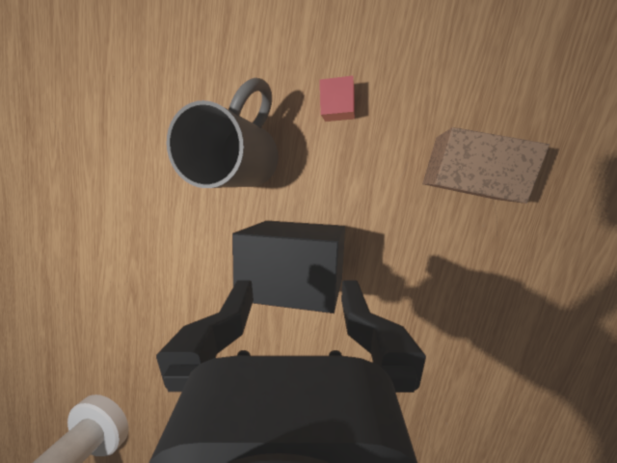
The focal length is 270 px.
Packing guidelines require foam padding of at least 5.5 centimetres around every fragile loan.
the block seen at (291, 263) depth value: 22.5 centimetres
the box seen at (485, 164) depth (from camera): 21.6 centimetres
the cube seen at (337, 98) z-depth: 24.9 centimetres
